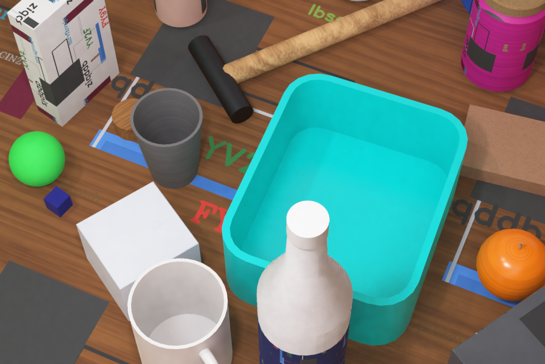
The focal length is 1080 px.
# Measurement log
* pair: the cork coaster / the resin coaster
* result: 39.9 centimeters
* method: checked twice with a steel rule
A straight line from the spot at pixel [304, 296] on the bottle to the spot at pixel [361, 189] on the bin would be 32.6 centimeters long.
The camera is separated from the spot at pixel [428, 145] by 111.6 centimeters.
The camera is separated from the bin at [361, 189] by 112 centimeters.
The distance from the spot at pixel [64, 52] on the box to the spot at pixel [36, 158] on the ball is 11.1 centimeters.
